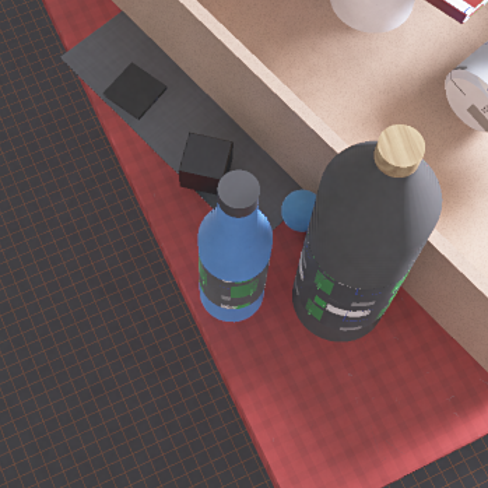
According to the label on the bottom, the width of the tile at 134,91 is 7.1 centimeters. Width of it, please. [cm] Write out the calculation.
True size = 7.1 cm (given)
There's nothing to calculate: the width is 7.1 cm.
